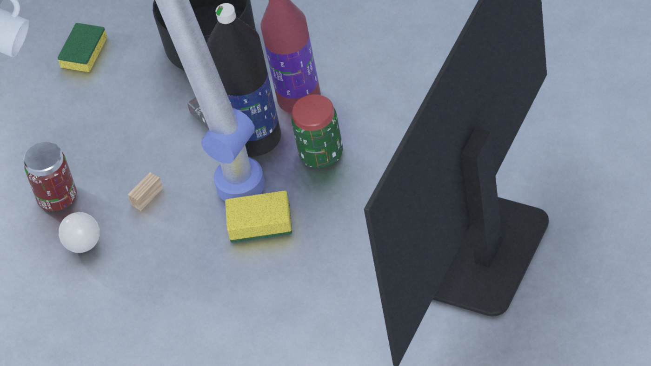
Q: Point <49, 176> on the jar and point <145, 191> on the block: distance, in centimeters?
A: 16
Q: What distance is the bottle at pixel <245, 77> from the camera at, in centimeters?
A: 343
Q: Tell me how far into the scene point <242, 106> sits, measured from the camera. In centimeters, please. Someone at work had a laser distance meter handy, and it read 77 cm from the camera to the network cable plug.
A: 348
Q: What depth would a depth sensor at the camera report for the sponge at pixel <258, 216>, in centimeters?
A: 345
